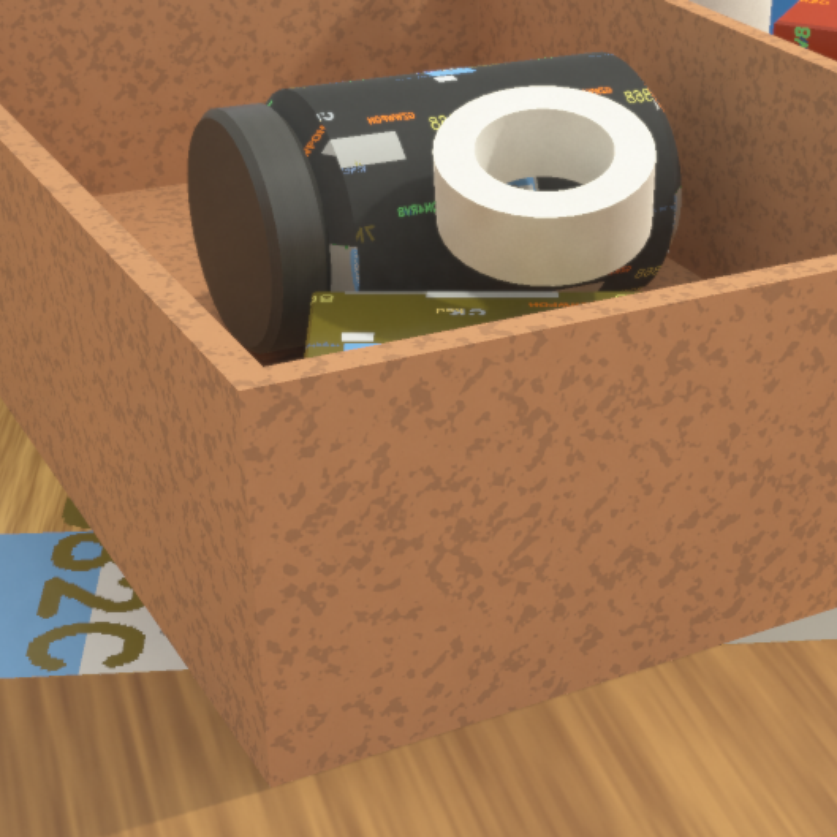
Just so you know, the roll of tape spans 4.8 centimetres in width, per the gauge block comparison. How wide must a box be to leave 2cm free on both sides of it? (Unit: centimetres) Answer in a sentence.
That comes to 8.8cm.
